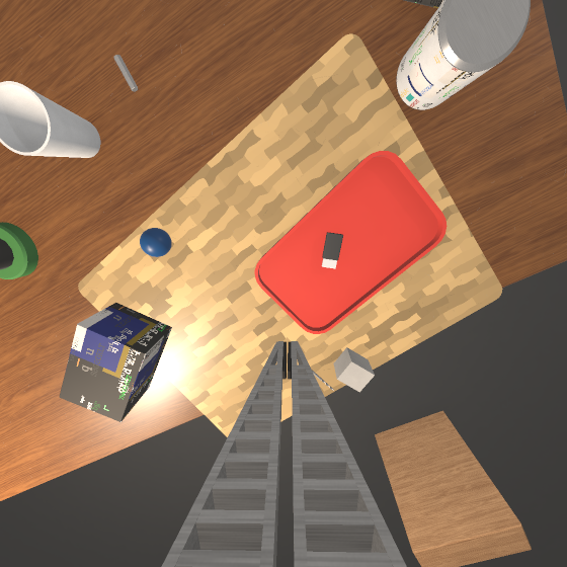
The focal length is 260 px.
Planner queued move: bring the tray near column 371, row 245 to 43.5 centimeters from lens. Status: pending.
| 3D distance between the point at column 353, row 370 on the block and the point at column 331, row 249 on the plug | 19.2 centimeters |
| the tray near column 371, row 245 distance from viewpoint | 38.5 centimeters |
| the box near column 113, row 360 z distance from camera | 37.7 centimeters |
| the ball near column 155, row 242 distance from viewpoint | 36.4 centimeters |
